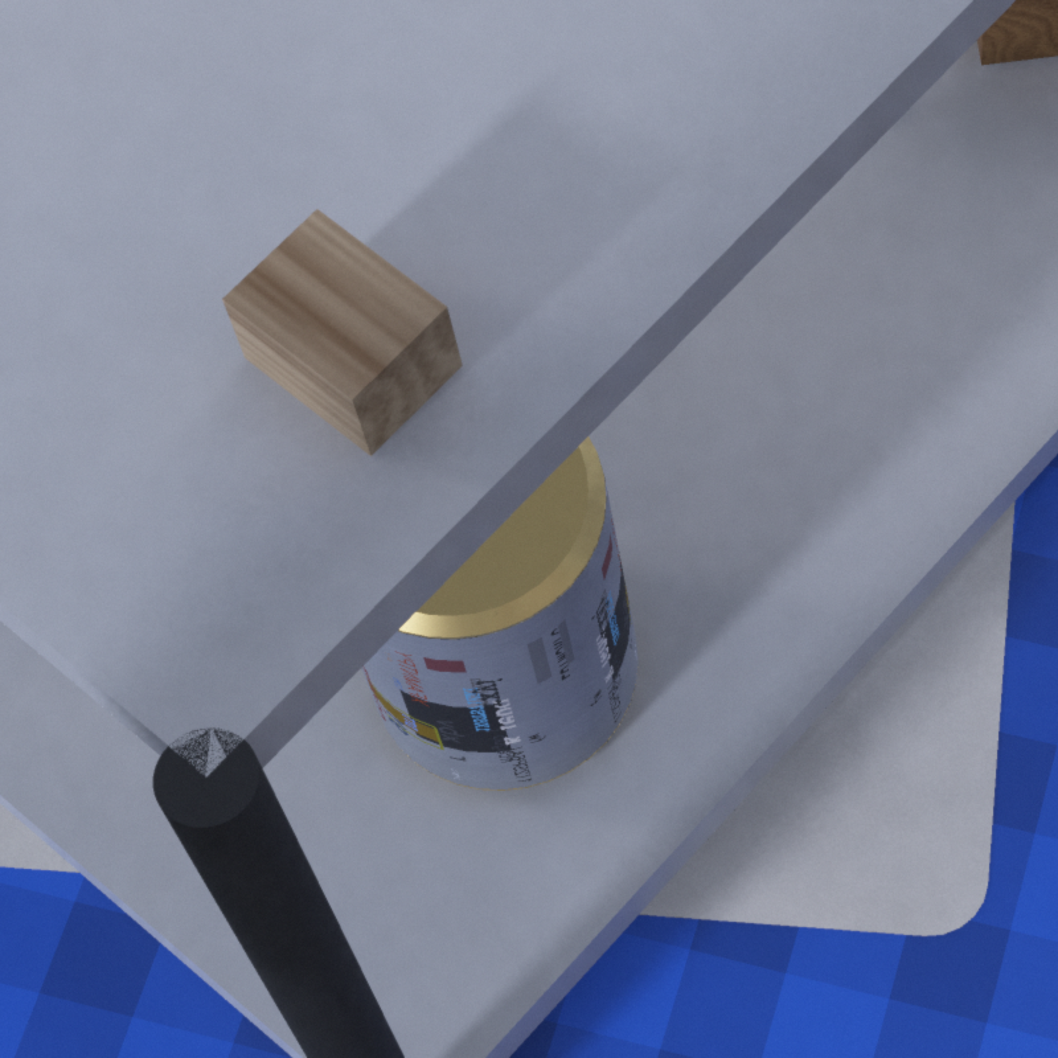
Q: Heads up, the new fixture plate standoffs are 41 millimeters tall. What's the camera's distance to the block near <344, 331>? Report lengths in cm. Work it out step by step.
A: Real span: about 4.2 cm
Edges: (259, 264), (430, 398)
Apparent span = sqrt((430 - 259)^2 + (398 - 264)^2) = 217 px
Focal length: about 3210 px
Distance = focal length * real span / apparent span = 3210 * 4.2 / 217 = 62.1 cm
